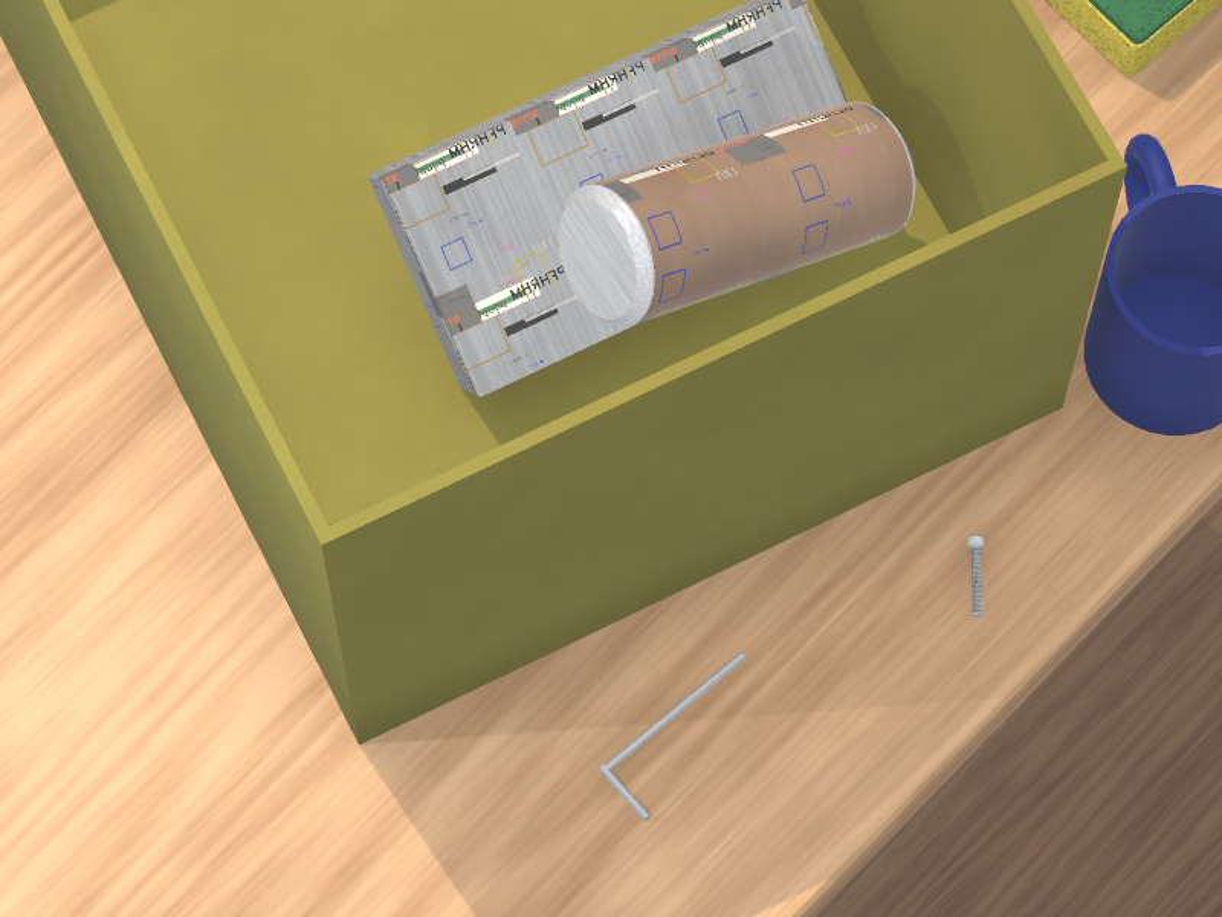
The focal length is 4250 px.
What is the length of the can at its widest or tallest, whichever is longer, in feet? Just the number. 0.5
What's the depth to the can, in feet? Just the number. 5
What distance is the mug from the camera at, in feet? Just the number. 5.4
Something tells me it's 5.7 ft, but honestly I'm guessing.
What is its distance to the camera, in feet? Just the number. 5.4
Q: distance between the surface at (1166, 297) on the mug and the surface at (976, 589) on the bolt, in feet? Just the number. 0.5
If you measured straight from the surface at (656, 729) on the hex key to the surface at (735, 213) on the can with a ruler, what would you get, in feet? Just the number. 0.7
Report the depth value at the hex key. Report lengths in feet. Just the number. 5.2
